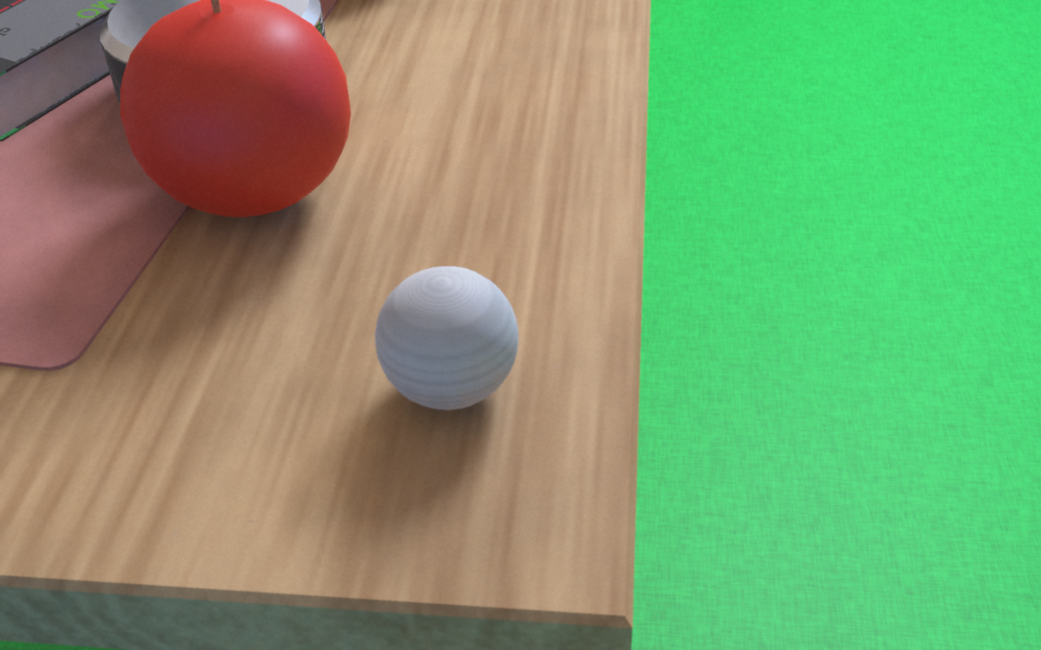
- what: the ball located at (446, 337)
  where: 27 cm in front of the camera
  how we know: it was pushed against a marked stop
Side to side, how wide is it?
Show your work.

Depth ~ 27.0 cm (your figure)
Endpoints: (375, 338), (518, 338)
Size in the image = 518 - 375 = 143 px
Focal length ~ 1140 px
Real size = depth * size in the image / focal length = 27.0 * 143 / 1140 = 3.4 cm
